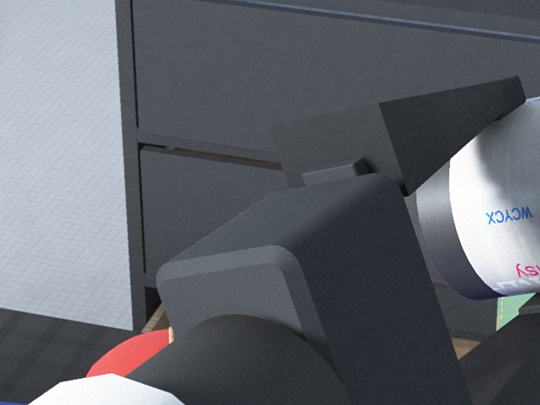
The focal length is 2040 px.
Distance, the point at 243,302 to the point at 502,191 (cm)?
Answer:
12.9
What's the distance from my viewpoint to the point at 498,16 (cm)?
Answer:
173.2
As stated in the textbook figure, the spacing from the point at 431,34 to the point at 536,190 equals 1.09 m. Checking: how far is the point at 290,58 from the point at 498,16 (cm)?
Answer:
18
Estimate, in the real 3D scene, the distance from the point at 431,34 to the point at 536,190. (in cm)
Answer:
109
